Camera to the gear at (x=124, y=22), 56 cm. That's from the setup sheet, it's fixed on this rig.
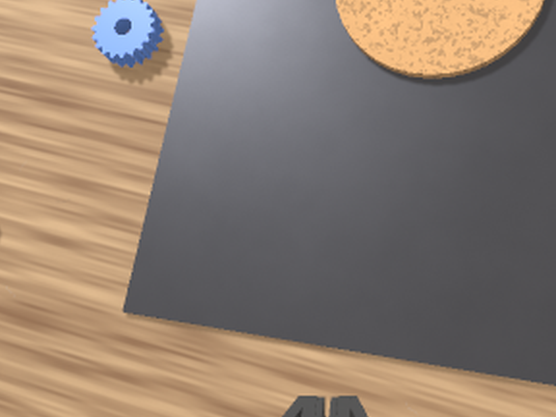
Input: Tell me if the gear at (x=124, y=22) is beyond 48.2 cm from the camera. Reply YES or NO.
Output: YES
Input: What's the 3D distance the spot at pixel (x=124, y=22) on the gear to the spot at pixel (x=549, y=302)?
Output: 33.2 cm
